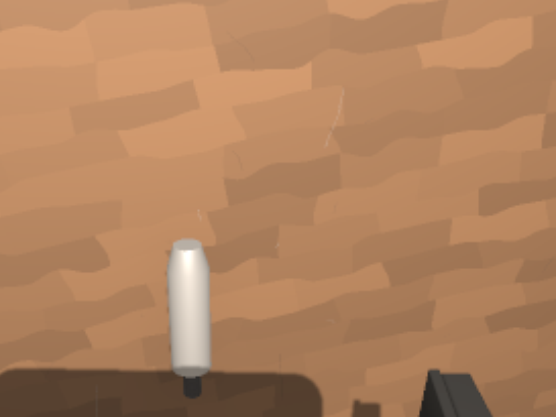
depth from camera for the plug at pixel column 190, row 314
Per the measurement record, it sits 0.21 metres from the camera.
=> 0.21 metres.
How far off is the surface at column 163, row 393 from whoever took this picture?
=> About 0.24 metres.
